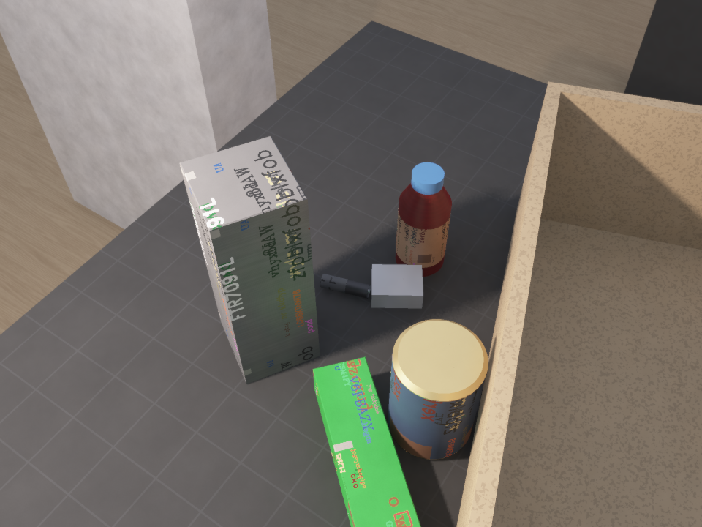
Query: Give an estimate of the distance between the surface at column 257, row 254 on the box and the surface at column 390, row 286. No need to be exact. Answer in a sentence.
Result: It comes to 8 inches.
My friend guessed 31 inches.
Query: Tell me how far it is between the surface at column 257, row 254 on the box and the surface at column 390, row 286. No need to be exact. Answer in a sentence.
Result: That's roughly 8 inches.
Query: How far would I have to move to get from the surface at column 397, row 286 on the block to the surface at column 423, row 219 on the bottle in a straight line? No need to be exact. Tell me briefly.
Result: About 3 inches, straight-line.
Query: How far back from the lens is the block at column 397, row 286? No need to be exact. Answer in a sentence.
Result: It's roughly 27 inches from the lens.
